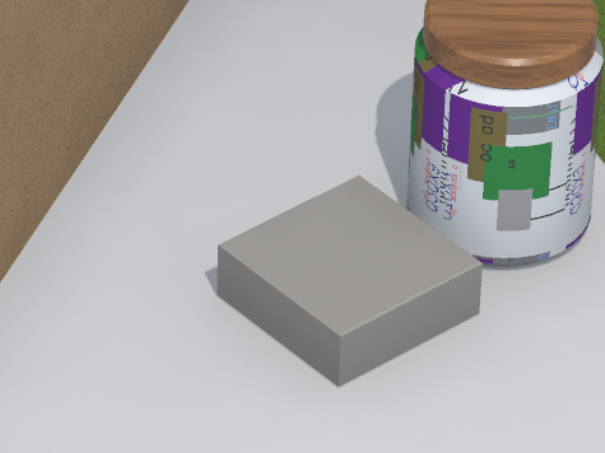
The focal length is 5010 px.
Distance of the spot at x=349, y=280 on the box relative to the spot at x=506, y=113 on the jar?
0.09 m
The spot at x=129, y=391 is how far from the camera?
1.99 m
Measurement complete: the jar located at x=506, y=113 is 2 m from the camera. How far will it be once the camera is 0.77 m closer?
1.23 m
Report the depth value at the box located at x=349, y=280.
2 m
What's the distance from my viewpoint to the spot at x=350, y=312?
1.98 m
